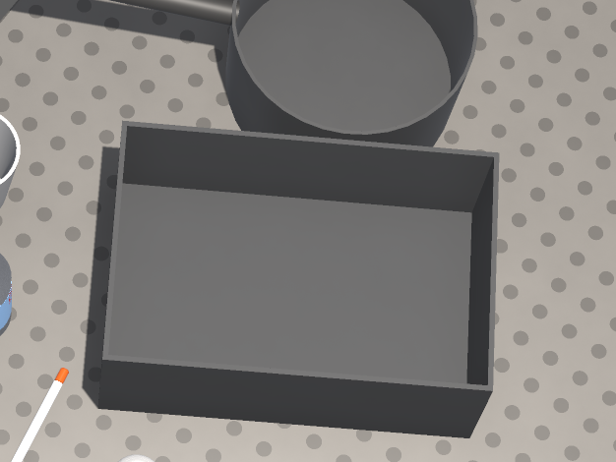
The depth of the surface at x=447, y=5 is 2.37 m.
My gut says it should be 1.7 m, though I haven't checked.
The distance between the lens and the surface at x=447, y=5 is 2.37 m.
